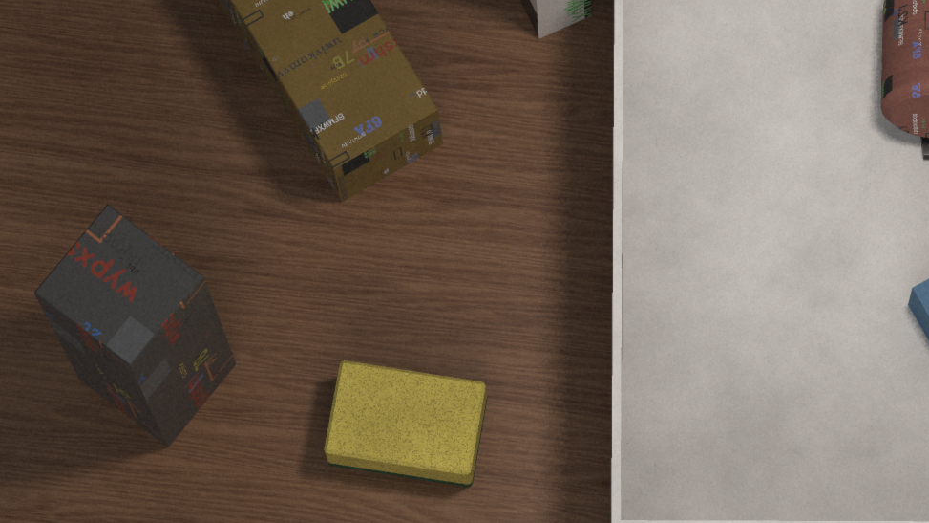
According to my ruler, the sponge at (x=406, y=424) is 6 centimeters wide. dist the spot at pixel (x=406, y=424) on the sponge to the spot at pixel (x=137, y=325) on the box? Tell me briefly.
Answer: 21 centimeters
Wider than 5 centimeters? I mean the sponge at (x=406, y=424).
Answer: Yes
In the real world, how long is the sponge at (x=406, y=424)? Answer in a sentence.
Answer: It's 9 centimeters long.
